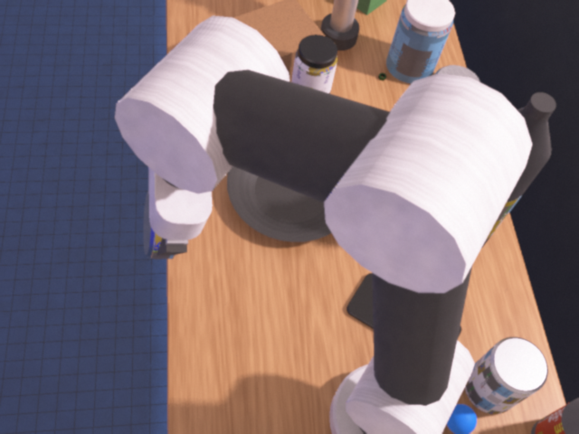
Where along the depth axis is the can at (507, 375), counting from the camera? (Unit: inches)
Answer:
32.5
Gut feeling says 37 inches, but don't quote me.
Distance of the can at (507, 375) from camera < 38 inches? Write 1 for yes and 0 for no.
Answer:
1
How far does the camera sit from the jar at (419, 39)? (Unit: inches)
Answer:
43.4
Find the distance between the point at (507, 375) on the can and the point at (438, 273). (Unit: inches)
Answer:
17.7
